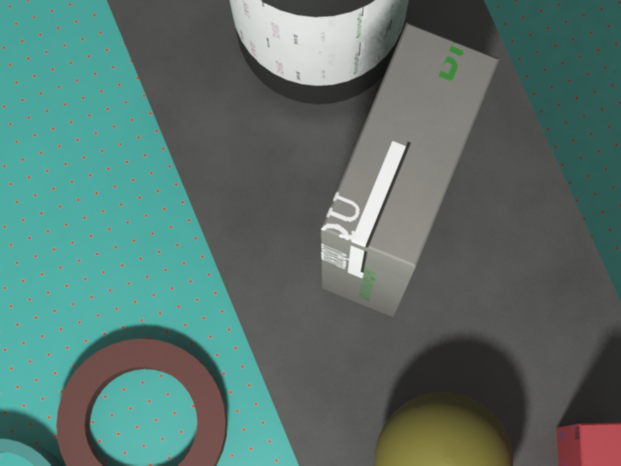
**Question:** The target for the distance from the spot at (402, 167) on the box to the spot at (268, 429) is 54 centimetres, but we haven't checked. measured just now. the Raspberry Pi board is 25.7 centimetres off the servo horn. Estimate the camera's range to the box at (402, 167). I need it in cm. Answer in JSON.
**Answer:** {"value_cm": 58.9}

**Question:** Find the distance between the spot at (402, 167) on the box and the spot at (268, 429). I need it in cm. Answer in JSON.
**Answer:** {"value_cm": 49.2}

